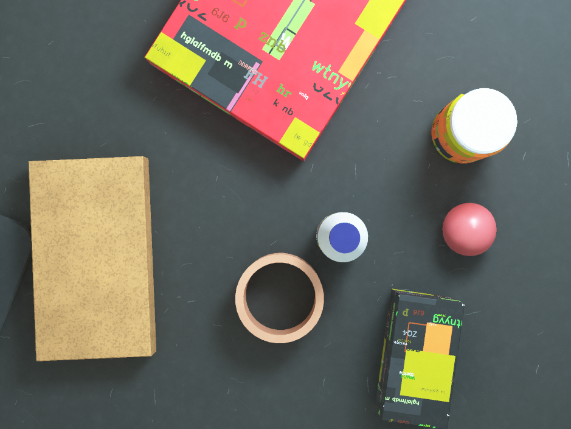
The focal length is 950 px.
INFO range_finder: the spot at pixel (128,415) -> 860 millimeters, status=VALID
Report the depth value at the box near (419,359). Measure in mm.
approx. 794 millimetres
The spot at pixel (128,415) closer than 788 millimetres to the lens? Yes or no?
no
